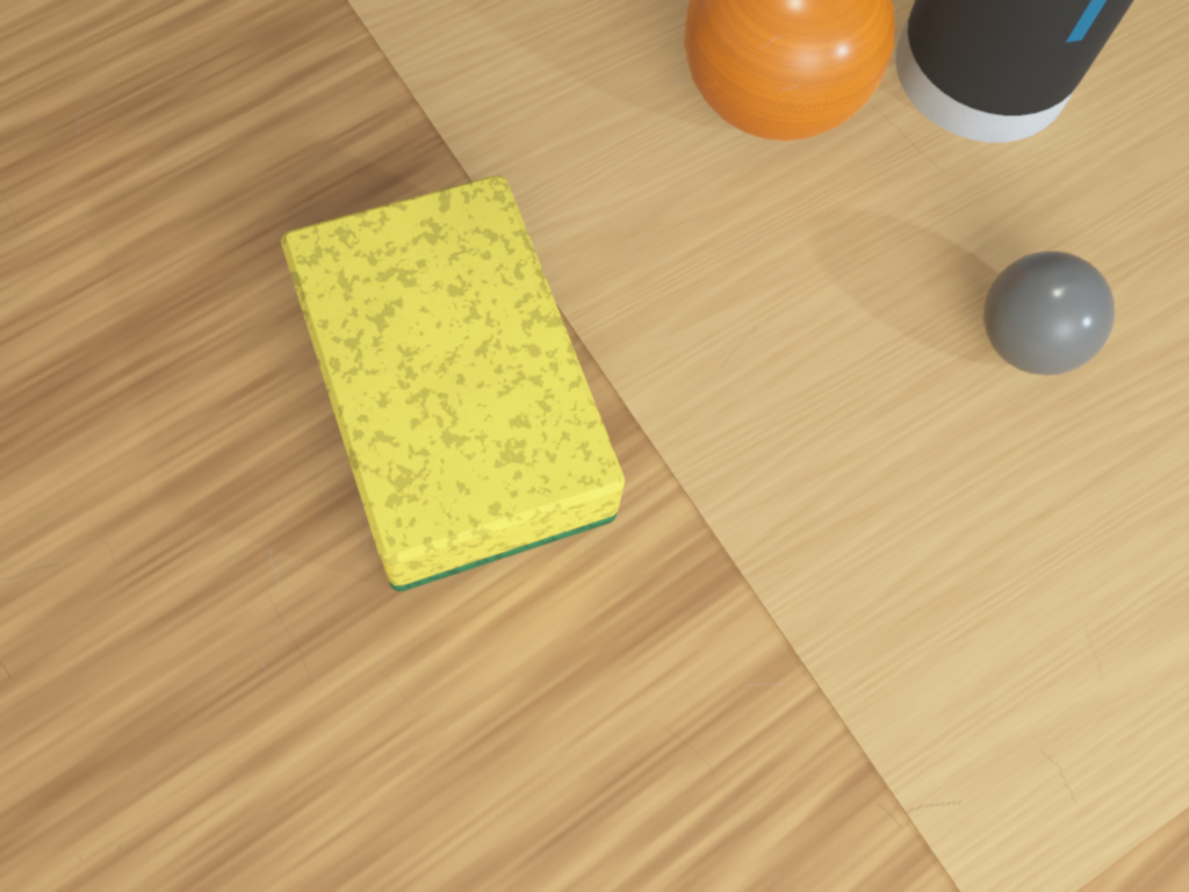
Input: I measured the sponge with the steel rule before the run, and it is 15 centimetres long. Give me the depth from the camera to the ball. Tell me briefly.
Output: Depth: 49.9 centimetres.
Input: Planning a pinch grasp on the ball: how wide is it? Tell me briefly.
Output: 5 centimetres wide.
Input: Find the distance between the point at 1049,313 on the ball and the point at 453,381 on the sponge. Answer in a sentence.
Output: It comes to 23.9 centimetres.
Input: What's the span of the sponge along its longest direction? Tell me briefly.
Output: 15 centimetres, going by the figure you gave.
